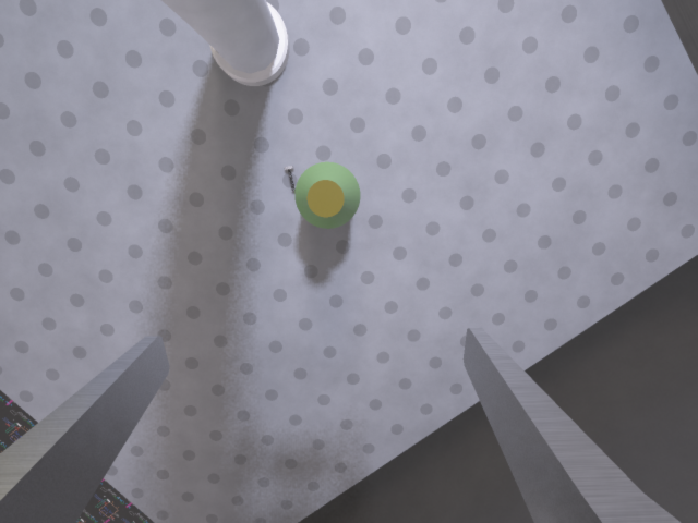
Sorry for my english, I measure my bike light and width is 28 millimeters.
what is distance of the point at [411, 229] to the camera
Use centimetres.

Around 47.6 centimeters

